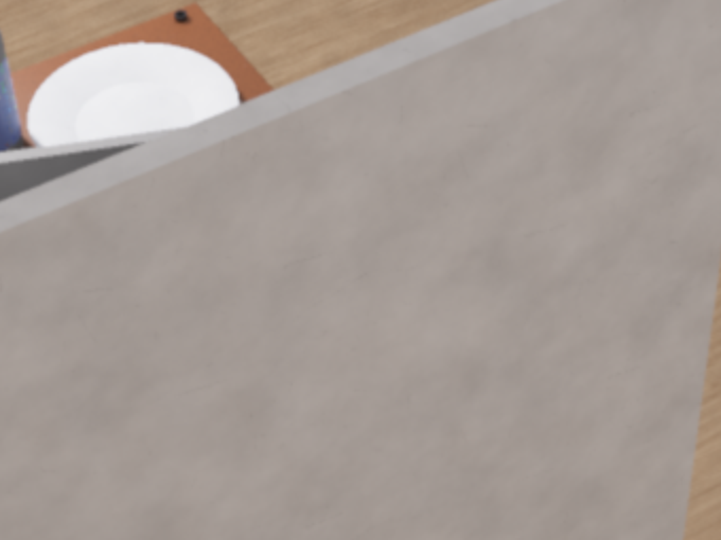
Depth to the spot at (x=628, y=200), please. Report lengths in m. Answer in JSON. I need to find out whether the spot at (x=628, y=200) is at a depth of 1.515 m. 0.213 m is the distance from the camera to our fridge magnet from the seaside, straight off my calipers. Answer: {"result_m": 1.257}
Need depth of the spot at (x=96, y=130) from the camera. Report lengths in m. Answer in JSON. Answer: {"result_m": 1.911}
